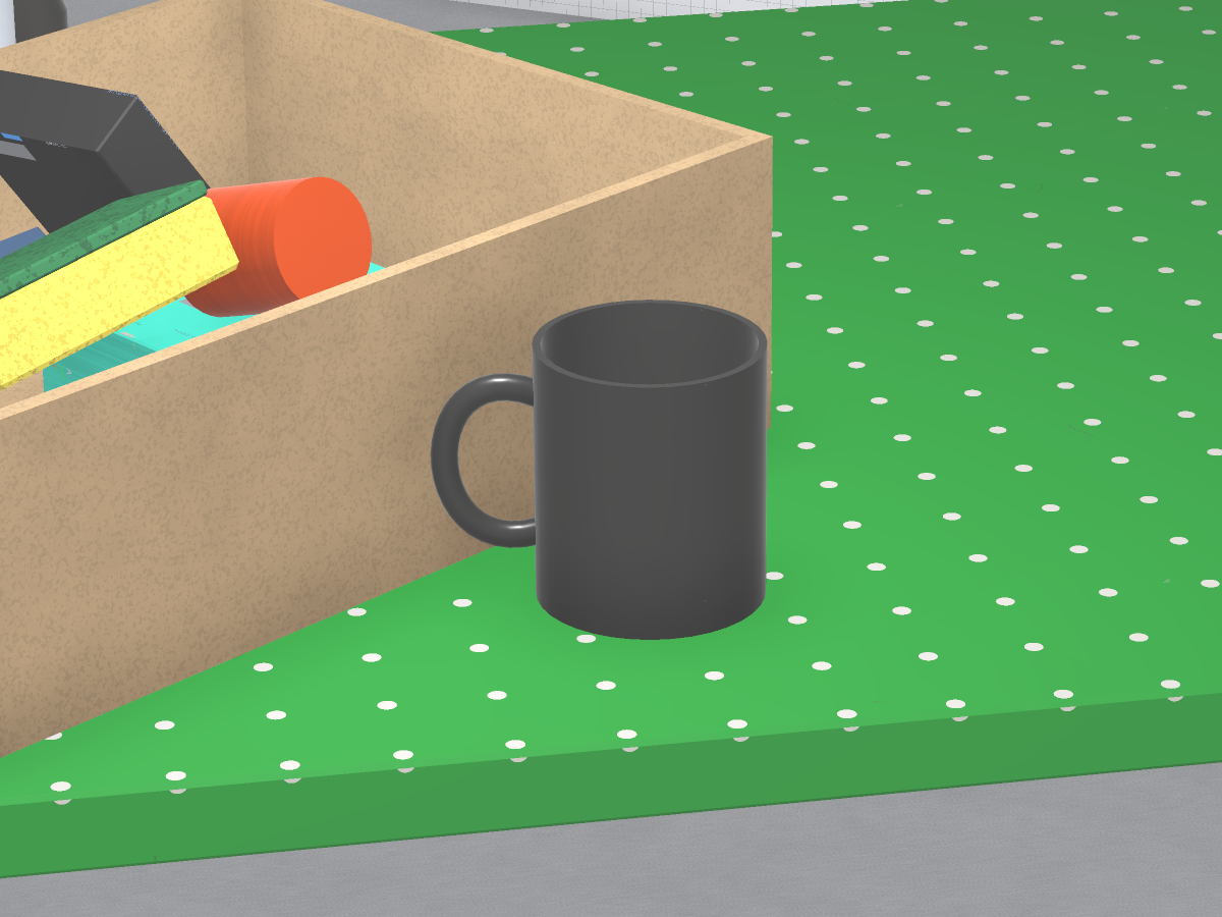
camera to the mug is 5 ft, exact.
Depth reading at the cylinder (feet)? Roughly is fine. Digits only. 5
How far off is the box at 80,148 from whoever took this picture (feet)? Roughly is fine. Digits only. 5
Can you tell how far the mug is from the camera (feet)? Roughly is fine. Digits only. 5
